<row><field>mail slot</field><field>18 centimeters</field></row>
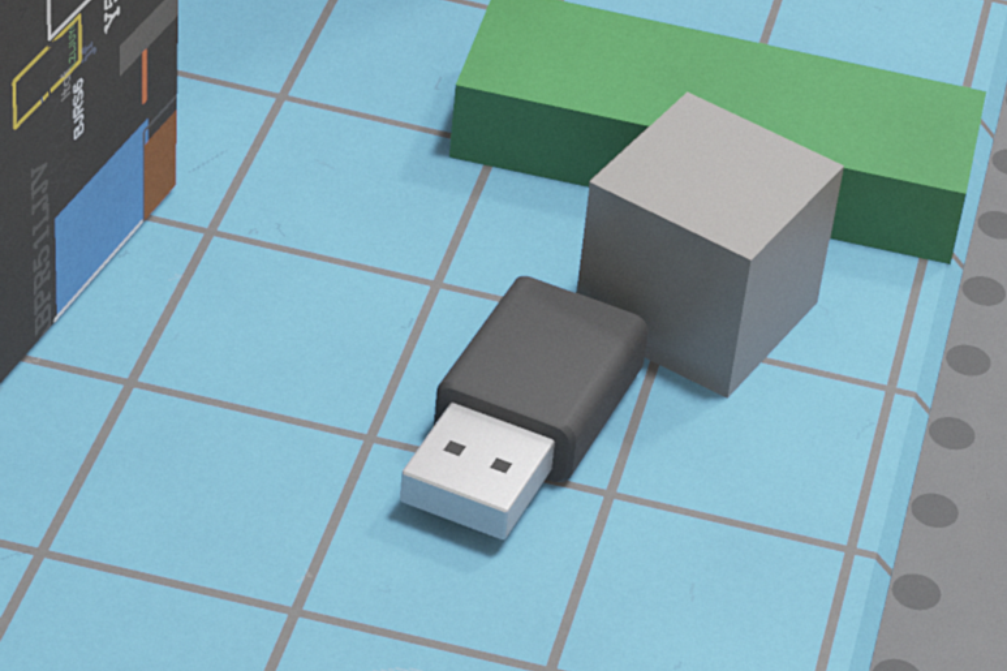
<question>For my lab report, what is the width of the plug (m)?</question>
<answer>approximately 0.017 meters</answer>
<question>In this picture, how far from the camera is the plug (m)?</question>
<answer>approximately 0.334 meters</answer>
